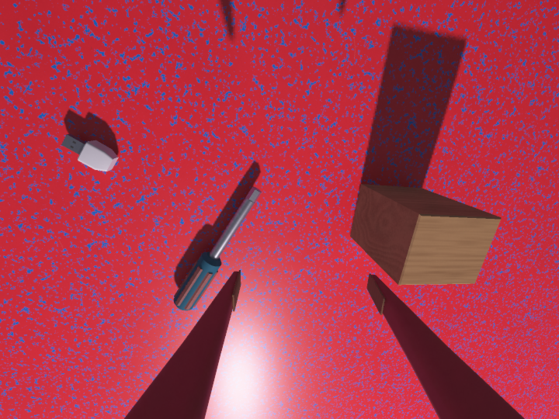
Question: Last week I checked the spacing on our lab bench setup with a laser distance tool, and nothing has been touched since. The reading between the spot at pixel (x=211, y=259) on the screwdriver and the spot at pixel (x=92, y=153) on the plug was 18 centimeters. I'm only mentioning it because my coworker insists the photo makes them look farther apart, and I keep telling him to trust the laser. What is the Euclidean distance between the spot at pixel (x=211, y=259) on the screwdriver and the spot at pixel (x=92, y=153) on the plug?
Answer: 18 centimeters.

